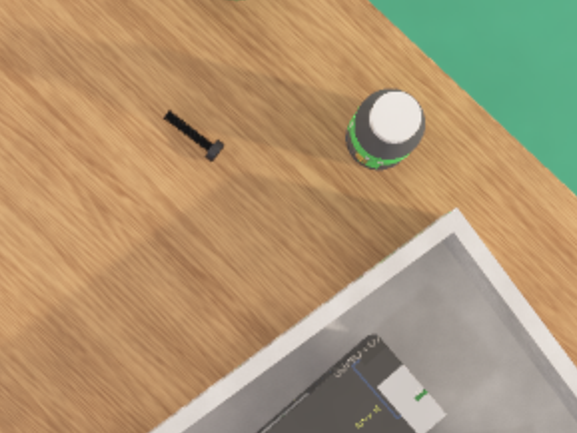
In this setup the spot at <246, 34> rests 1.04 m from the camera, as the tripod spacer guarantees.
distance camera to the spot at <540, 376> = 1.03 m
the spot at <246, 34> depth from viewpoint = 1.04 m
